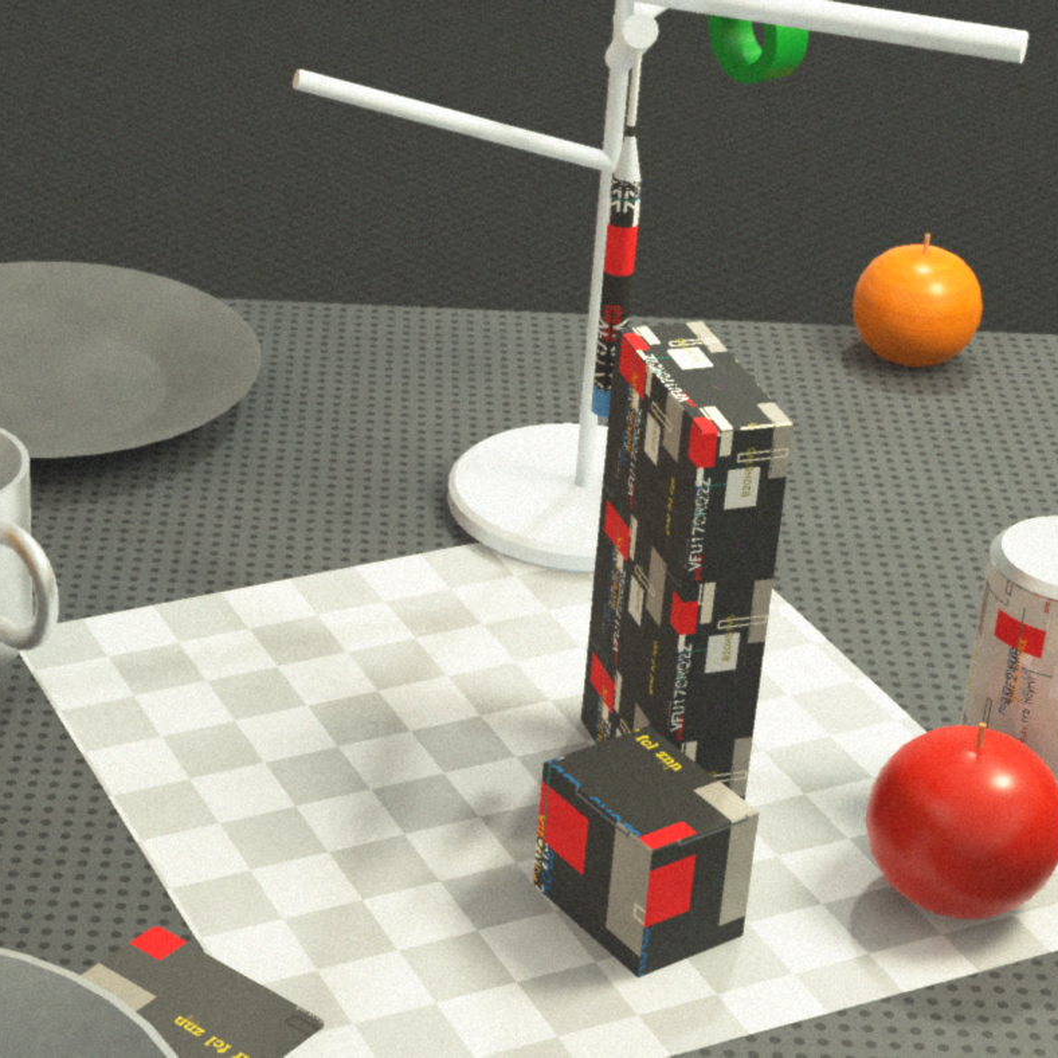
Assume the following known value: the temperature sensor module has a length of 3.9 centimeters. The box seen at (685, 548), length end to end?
16.3 centimeters

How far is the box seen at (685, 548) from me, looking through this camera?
108.1 centimeters

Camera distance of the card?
104.8 centimeters

